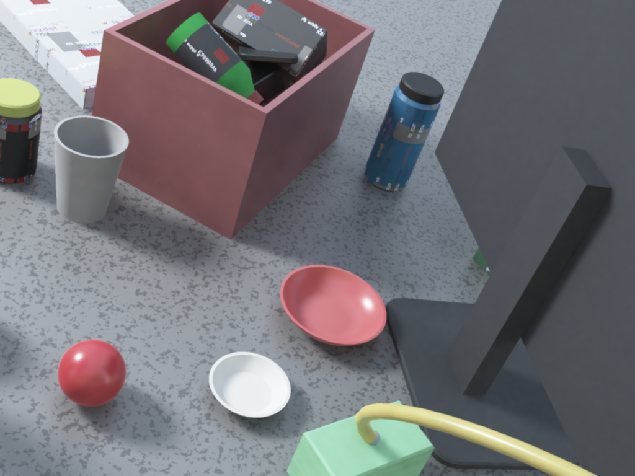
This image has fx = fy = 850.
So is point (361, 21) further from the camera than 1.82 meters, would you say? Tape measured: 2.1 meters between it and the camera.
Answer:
Yes.
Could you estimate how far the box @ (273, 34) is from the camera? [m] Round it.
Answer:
1.4 meters.
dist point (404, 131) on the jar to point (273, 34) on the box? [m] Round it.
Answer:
0.27 meters.
